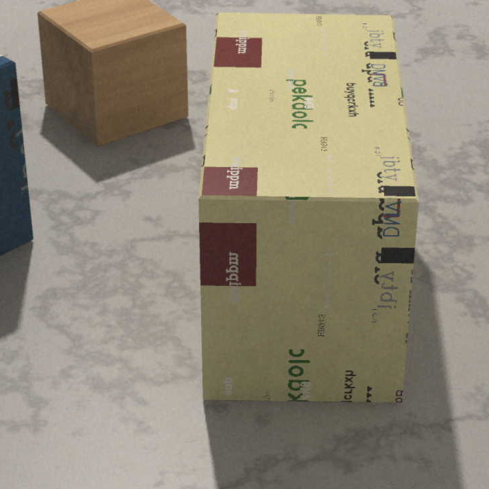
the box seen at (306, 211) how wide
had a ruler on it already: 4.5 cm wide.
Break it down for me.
Real span = 4.5 cm (given)
No estimate is needed, so the answer is 4.5 cm.
